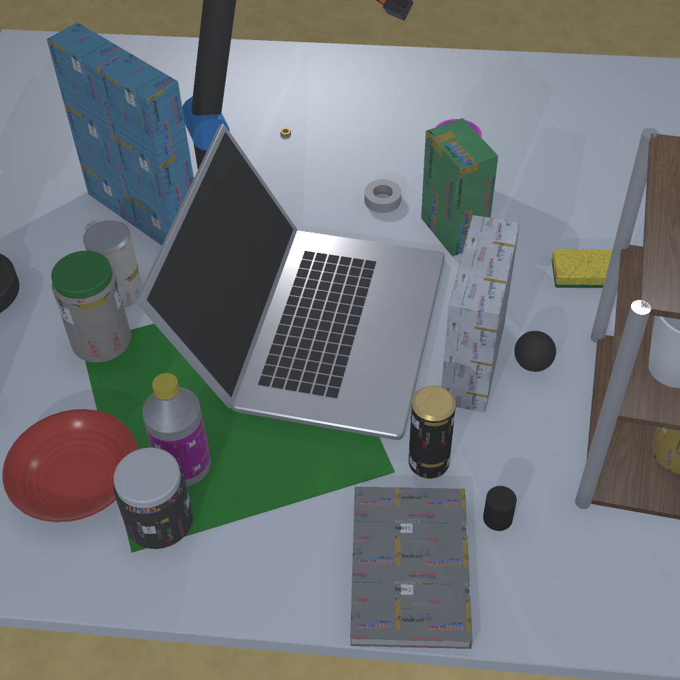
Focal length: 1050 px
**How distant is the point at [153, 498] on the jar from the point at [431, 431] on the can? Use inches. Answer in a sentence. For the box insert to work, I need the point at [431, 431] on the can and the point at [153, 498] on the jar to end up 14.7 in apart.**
Between the point at [431, 431] on the can and the point at [153, 498] on the jar, the distance is 13.3 in.

